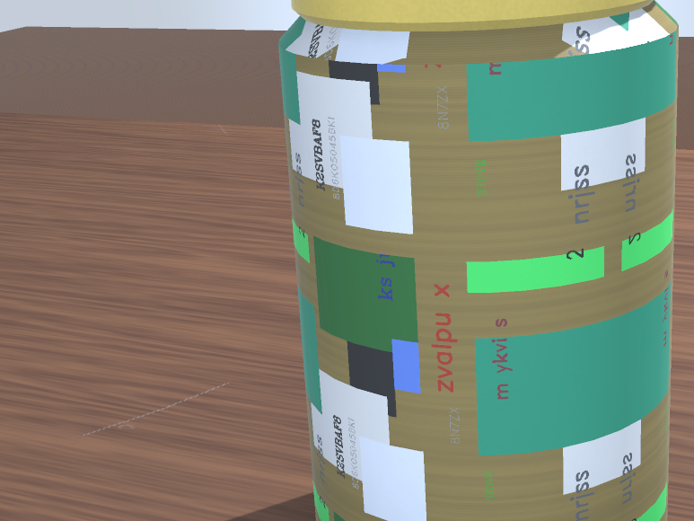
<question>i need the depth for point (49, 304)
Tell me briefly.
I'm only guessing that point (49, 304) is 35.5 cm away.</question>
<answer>Looks like 46.8 cm.</answer>
